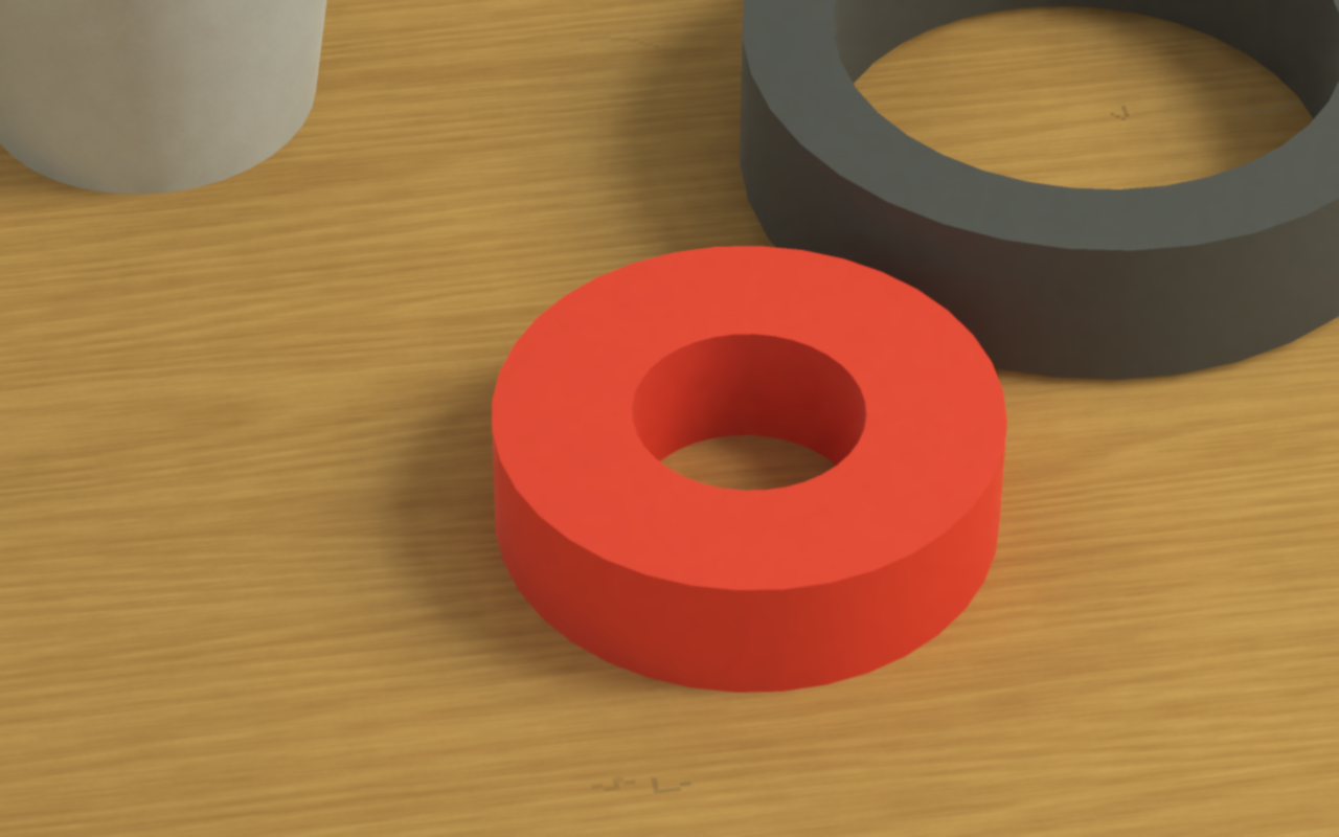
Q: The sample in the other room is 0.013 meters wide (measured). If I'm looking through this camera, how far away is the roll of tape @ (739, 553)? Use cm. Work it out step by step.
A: True span ≈ 6.8 cm
Endpoints: (494, 469), (1002, 469)
Span in pixels = 1002 − 494 = 508 px
Focal length ≈ 4390 px
Depth = focal length × true span / span in pixels = 4390 × 6.8 / 508 = 58.8 cm
